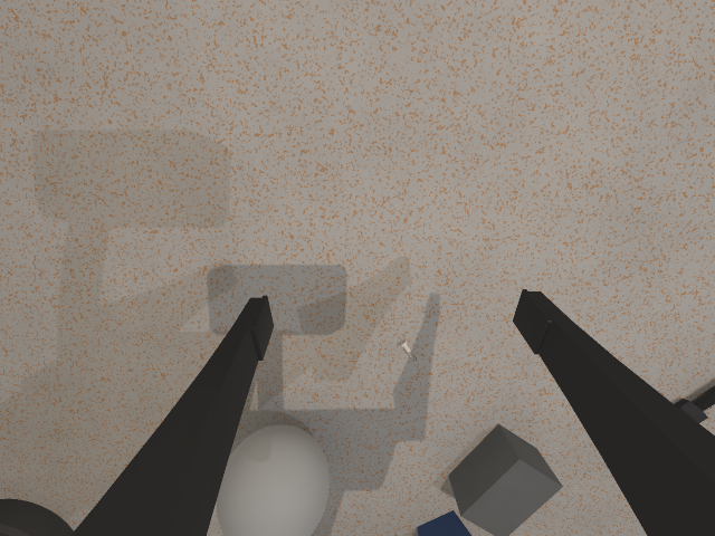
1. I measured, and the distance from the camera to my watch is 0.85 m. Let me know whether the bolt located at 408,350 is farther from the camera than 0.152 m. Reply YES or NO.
YES
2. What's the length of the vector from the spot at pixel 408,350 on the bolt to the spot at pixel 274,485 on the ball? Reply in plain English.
Between the spot at pixel 408,350 on the bolt and the spot at pixel 274,485 on the ball, the distance is 0.105 m.
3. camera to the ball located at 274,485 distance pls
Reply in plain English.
The ball located at 274,485 is at a depth of 0.162 m.
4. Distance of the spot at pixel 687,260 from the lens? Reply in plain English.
The spot at pixel 687,260 sits 0.185 m from the camera.
